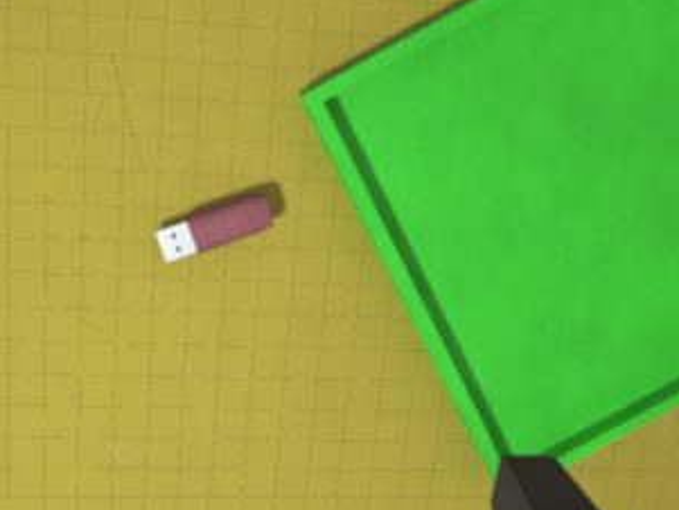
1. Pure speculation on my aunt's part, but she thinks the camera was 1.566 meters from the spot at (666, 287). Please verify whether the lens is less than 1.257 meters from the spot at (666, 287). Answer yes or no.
Yes
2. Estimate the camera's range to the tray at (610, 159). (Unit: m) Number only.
0.313
